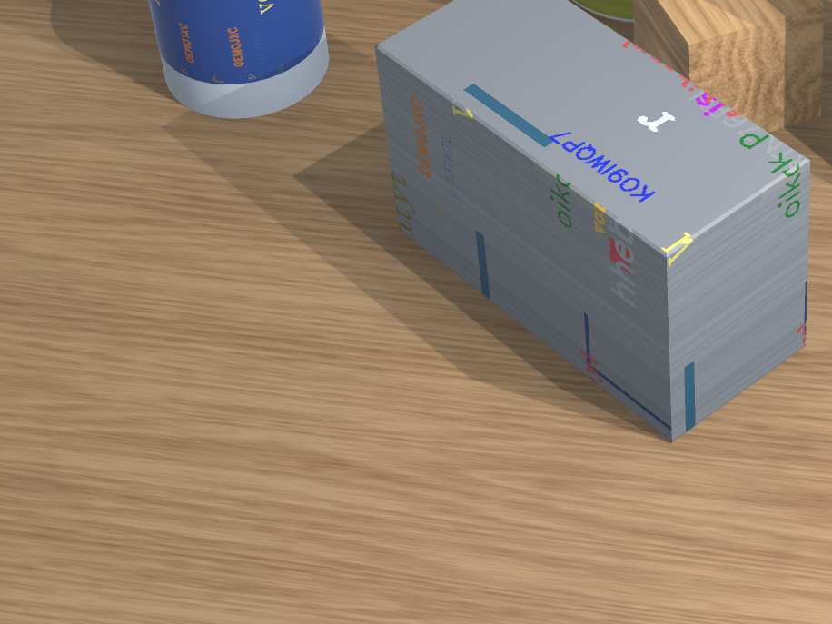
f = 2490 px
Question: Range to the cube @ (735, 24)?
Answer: 78.5 cm

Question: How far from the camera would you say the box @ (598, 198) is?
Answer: 68.7 cm

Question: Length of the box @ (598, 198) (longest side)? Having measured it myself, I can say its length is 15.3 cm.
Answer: 15.3 cm

